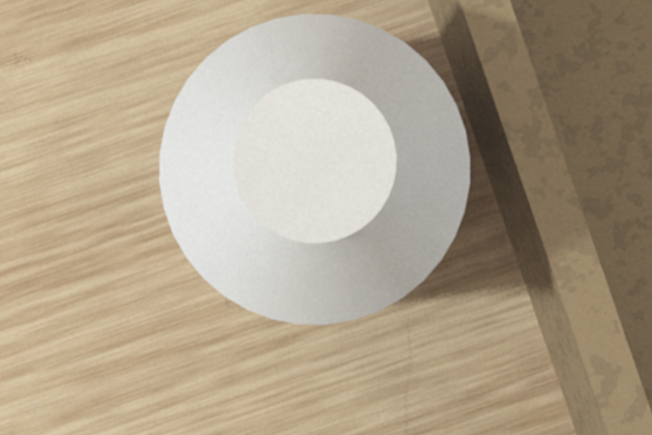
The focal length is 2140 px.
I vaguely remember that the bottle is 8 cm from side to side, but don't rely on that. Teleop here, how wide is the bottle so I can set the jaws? ~6 cm
